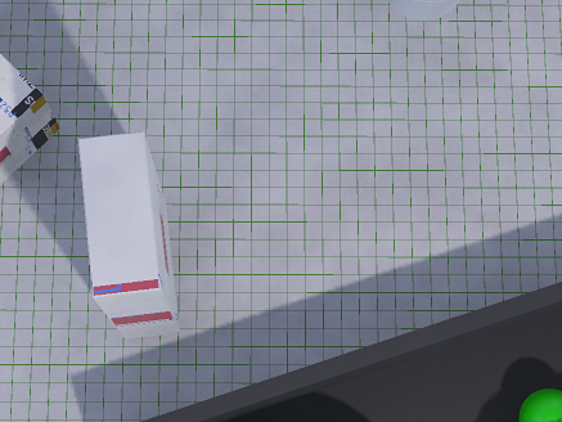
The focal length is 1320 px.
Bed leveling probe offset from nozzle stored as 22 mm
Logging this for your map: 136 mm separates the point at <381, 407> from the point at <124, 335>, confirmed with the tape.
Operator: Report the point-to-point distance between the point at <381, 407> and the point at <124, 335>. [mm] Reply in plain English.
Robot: From what you told me, 136 mm.
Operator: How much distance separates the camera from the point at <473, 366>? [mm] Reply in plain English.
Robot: Depth: 682 mm.
